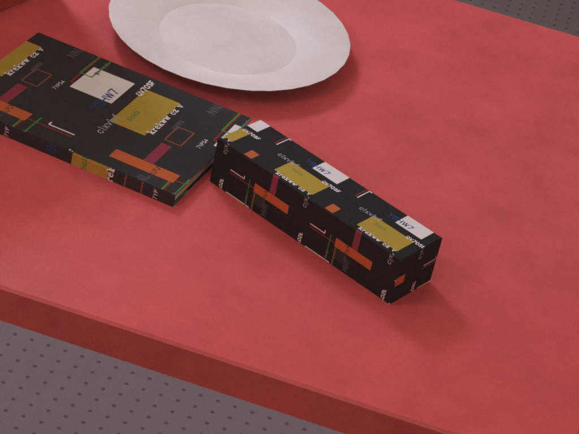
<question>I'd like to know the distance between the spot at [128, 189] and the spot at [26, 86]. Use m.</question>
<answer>0.14 m.</answer>
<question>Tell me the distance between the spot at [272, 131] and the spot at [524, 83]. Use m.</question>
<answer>0.31 m.</answer>
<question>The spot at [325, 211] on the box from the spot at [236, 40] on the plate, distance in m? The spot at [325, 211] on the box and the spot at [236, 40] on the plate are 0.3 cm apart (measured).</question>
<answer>0.3 cm can't be right. It looks like about 0.3 m.</answer>
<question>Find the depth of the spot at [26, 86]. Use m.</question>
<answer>1.37 m.</answer>
